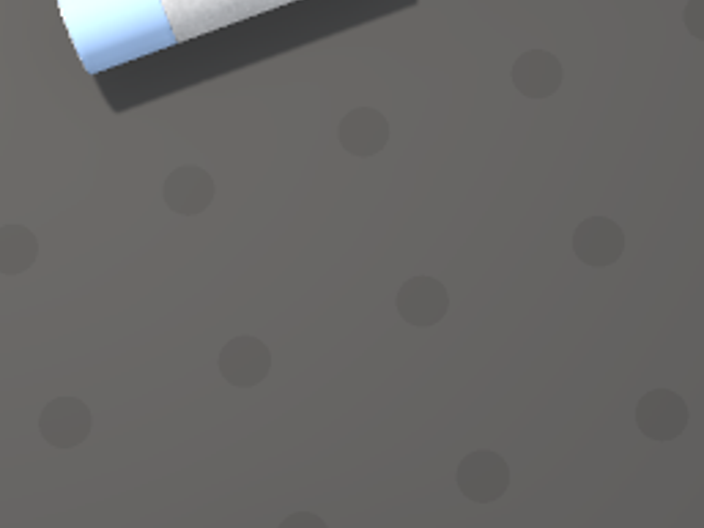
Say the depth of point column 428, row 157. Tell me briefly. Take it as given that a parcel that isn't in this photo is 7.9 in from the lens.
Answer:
Approximately 13.5 in.
